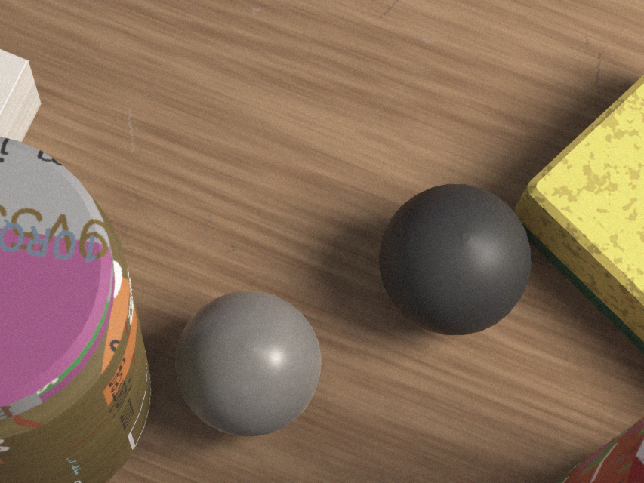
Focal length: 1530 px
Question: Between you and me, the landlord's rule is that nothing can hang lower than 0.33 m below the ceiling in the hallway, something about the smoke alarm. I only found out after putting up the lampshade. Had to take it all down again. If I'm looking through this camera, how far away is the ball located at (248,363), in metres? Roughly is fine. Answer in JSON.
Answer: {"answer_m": 0.4}

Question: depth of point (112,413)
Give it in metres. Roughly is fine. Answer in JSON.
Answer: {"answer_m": 0.36}

